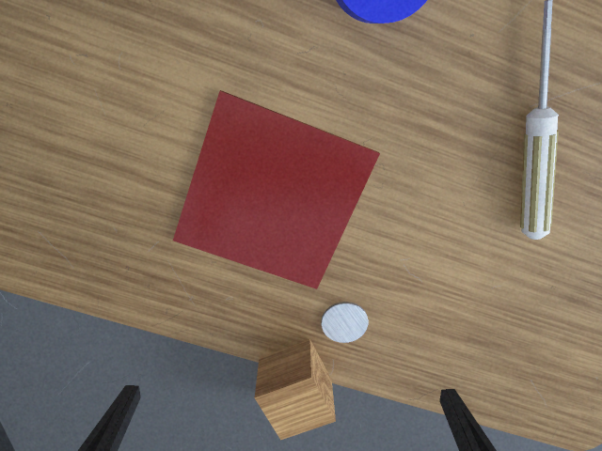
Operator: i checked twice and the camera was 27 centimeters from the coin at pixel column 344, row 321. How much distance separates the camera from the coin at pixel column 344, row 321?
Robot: 27 centimeters
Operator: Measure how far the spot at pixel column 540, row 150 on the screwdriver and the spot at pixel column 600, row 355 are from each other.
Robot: 15 centimeters
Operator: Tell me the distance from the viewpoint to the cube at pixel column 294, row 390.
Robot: 25 centimeters
